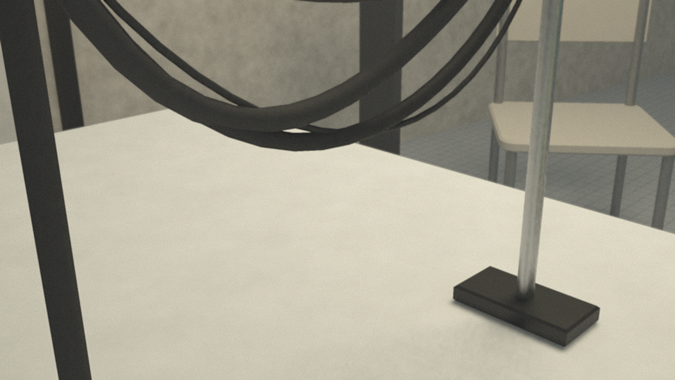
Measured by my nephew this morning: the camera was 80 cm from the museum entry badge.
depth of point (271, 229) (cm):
75
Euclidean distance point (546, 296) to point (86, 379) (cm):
39
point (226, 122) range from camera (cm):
32
